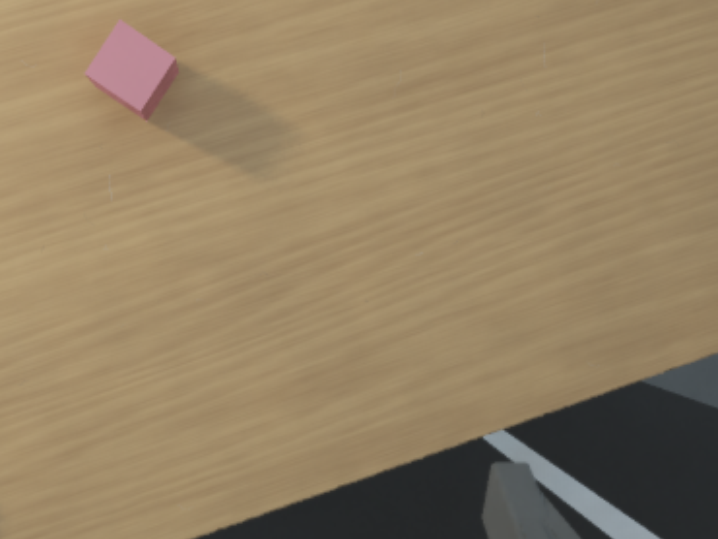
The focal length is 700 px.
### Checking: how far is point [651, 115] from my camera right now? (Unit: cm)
about 45.7 centimeters

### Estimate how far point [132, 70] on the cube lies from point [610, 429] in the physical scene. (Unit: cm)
about 83.2 centimeters

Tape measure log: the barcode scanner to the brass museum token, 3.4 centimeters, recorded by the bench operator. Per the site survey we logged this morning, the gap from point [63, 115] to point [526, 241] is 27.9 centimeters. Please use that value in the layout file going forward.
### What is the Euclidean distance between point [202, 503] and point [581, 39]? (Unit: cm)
about 35.7 centimeters

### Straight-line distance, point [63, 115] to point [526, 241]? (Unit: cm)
27.9 centimeters

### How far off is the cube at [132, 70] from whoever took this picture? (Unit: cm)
about 35.2 centimeters

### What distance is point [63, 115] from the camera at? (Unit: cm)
about 37.7 centimeters

